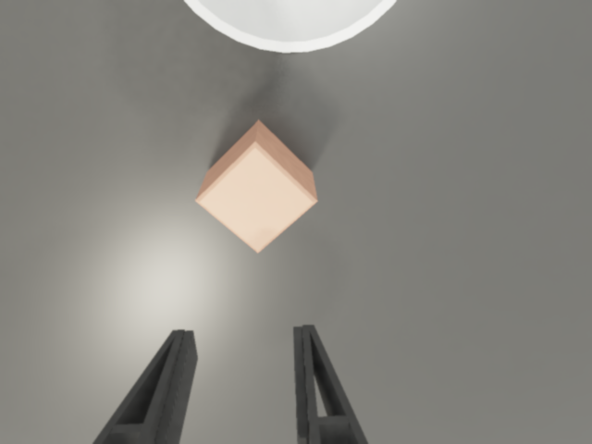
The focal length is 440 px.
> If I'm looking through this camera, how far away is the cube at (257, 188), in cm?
The cube at (257, 188) is at a depth of 16 cm.
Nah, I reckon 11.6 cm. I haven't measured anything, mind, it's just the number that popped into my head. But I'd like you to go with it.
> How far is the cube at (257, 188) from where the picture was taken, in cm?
Measured from the camera, the cube at (257, 188) is 16 cm away.
